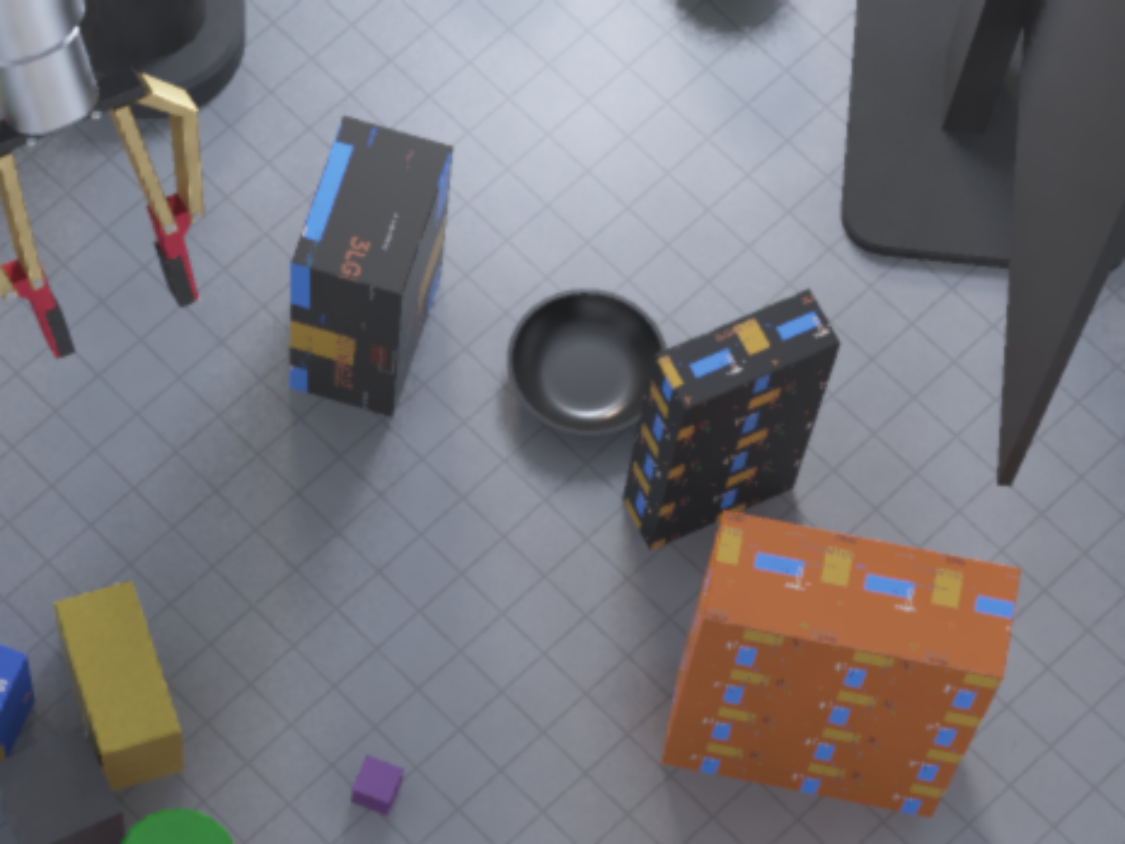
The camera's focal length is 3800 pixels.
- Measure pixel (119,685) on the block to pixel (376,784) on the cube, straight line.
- 0.15 m.
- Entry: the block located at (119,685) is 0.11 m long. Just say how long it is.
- 0.11 m.
